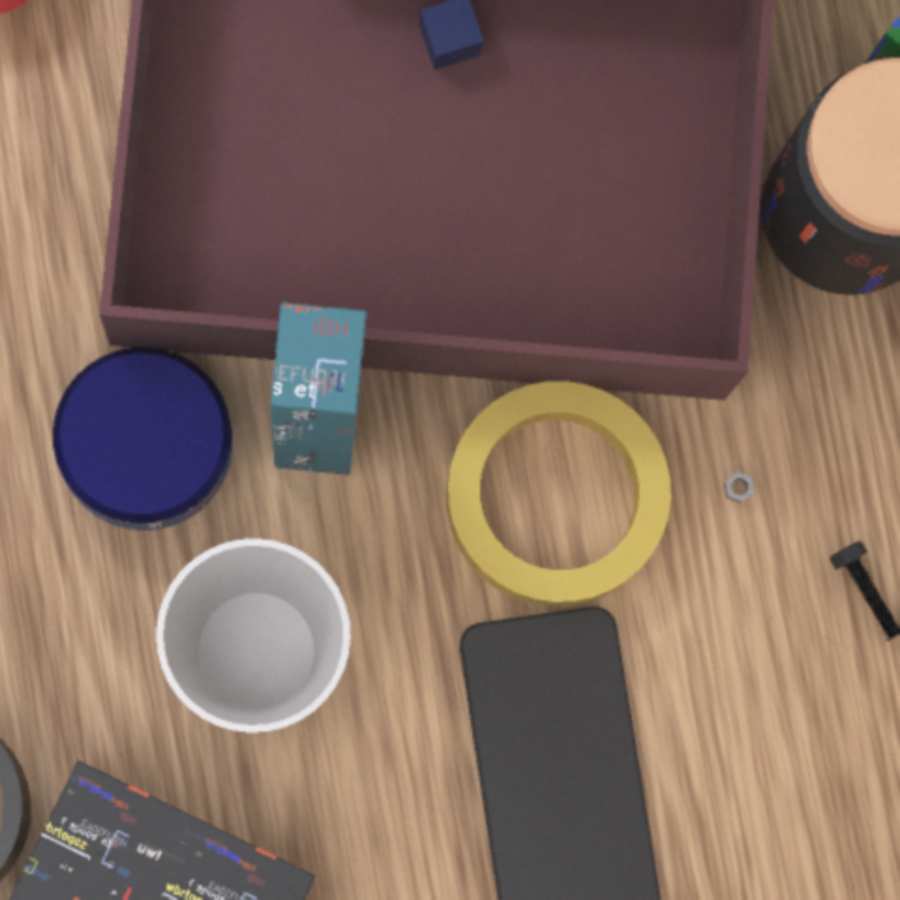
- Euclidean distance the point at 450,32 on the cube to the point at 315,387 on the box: 0.26 meters
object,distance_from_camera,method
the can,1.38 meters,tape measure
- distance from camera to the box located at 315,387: 1.24 meters
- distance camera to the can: 1.38 meters
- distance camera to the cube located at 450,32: 1.42 meters
